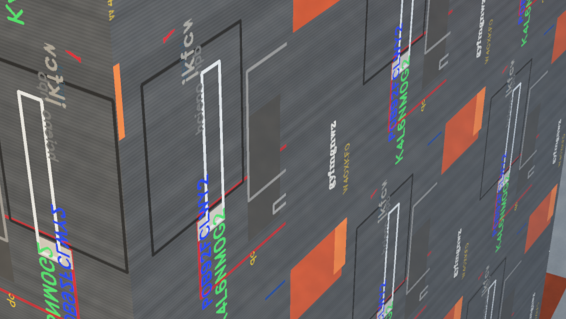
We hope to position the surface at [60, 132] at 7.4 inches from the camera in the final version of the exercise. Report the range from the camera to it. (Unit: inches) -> 6.6 inches
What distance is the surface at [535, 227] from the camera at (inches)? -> 13.5 inches
